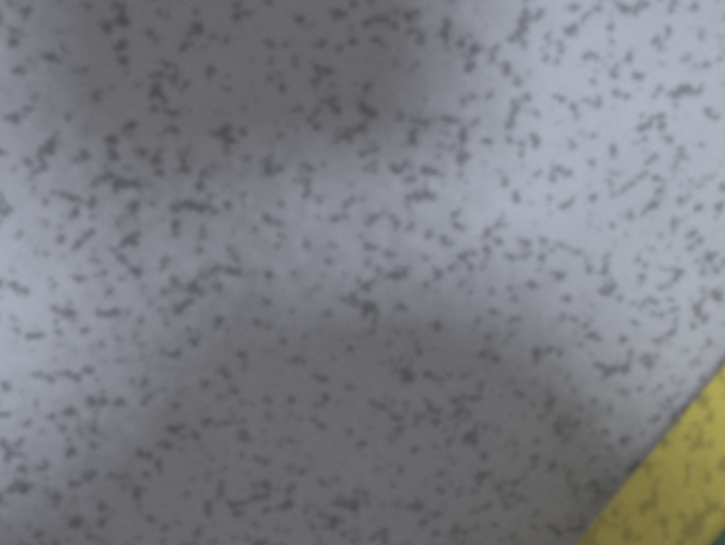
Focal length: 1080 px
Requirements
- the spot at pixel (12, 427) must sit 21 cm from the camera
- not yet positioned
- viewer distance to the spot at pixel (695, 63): 13.2 cm
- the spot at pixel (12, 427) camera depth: 15.3 cm
